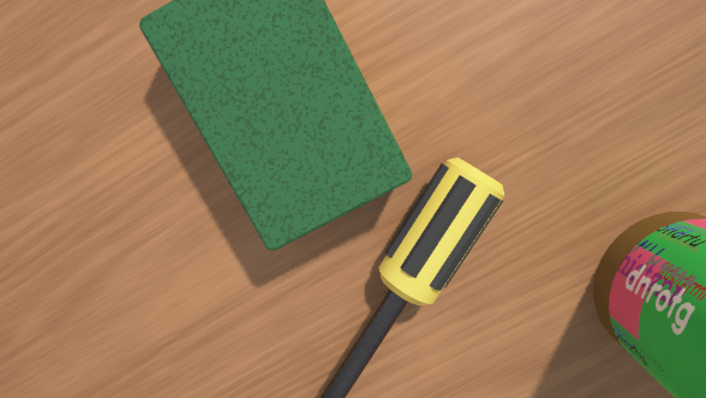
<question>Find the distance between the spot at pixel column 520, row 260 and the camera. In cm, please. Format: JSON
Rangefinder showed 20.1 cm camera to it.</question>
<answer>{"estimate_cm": 20.1}</answer>
